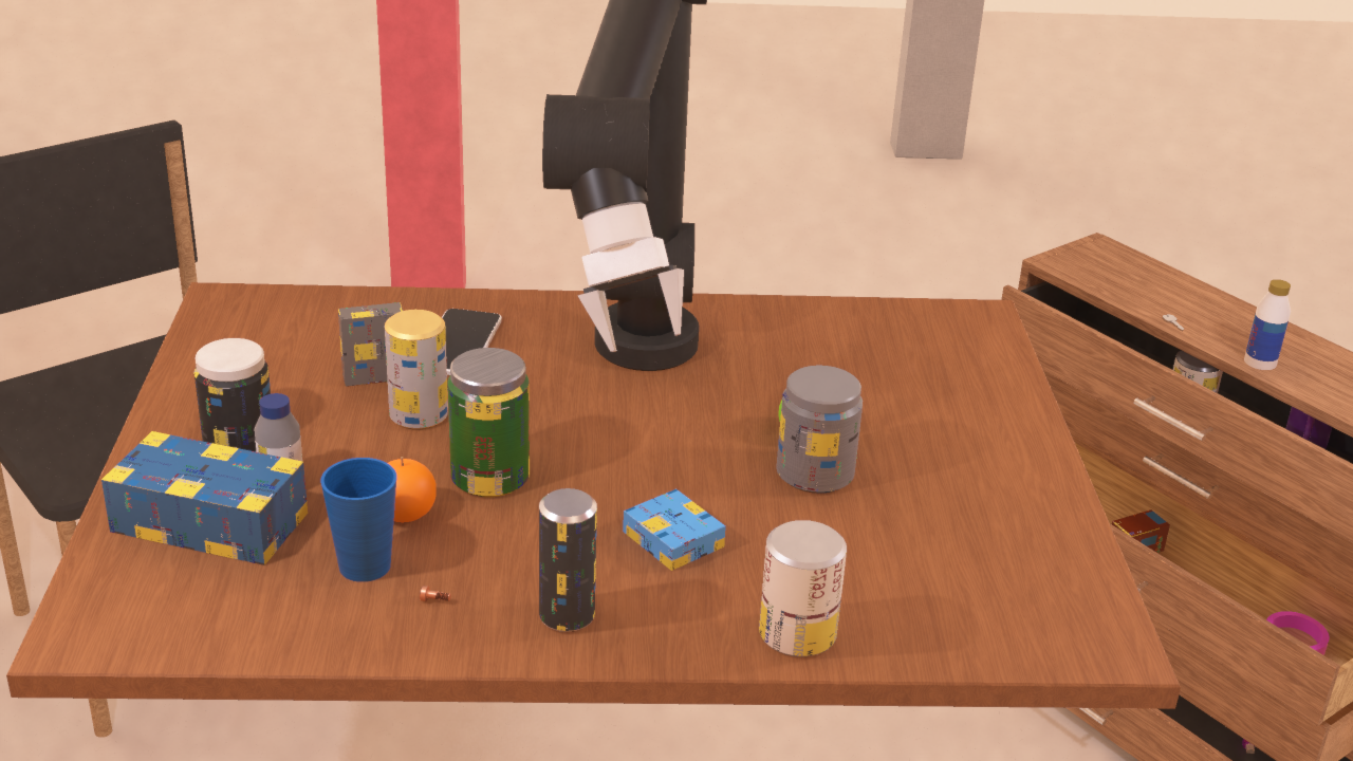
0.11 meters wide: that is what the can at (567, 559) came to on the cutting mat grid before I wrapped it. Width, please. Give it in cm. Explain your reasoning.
Physical size ≈ 11.0 cm (as stated)
Answer: 11.0 cm
